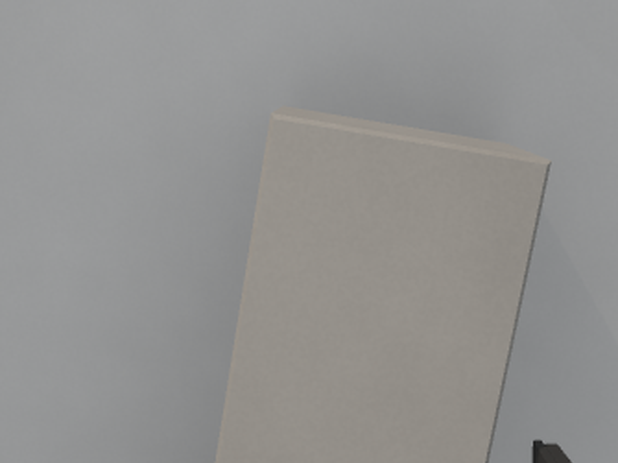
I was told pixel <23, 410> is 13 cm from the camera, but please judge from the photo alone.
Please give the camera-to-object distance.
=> About 15.4 cm.
